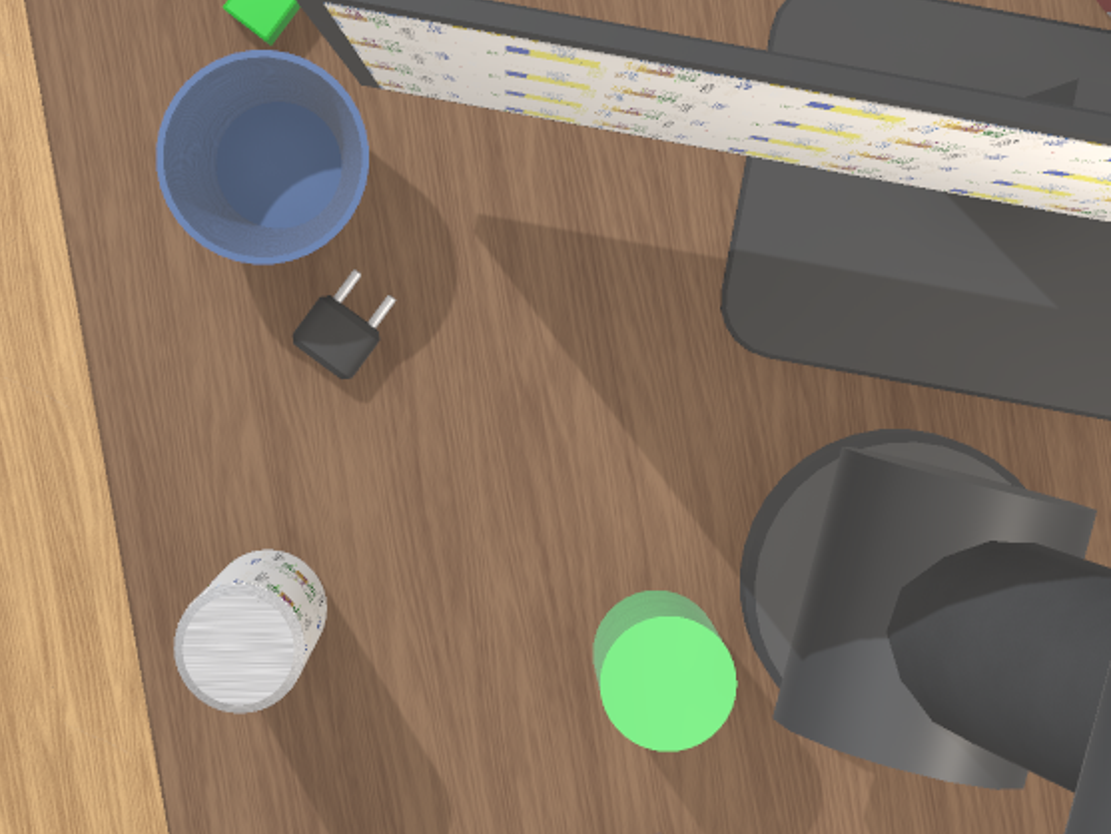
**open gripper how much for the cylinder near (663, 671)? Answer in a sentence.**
The span of the cylinder near (663, 671) from edge to edge is 55 mm.

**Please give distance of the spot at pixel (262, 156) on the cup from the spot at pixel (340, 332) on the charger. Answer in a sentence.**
The Euclidean distance from the spot at pixel (262, 156) on the cup to the spot at pixel (340, 332) on the charger measures 88 mm.

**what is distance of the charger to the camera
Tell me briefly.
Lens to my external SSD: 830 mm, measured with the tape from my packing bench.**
The camera is separated from the charger by 1133 mm.

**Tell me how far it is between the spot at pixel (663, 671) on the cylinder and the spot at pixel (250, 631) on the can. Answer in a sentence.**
The straight-line distance between the spot at pixel (663, 671) on the cylinder and the spot at pixel (250, 631) on the can is 176 mm.

